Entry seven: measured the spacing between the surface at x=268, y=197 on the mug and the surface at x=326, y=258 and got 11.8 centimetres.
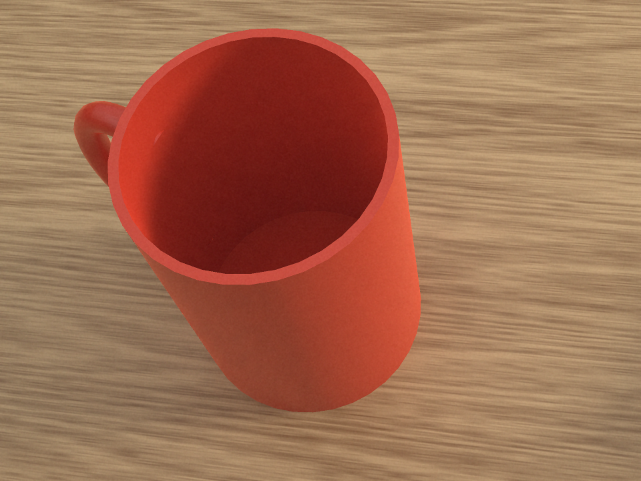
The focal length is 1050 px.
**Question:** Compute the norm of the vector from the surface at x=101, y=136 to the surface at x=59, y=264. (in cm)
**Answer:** Straight line: 8.7 centimetres.

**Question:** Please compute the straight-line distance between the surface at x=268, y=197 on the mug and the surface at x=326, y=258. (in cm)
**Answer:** That's given as 11.8 centimetres.

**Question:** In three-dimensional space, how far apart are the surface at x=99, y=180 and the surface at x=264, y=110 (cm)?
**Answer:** It comes to 11.2 centimetres.

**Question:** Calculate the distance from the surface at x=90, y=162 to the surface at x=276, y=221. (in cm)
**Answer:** 7.8 centimetres

